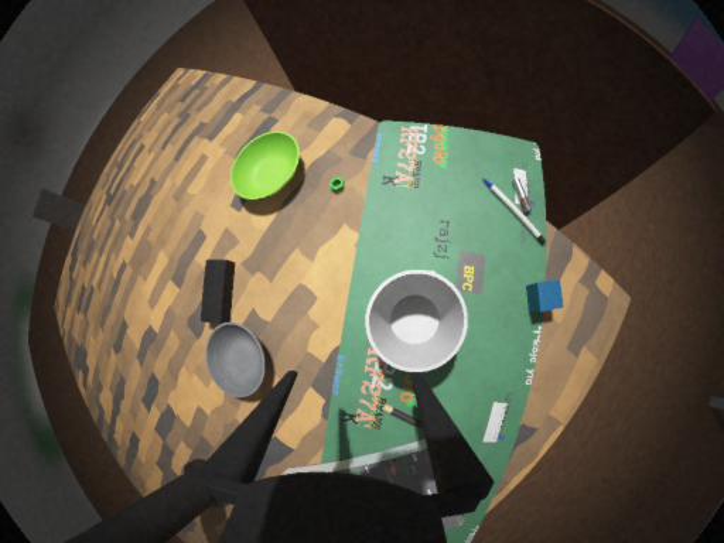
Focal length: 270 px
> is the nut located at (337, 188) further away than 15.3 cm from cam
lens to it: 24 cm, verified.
yes
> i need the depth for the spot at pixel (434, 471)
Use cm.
about 6.3 cm
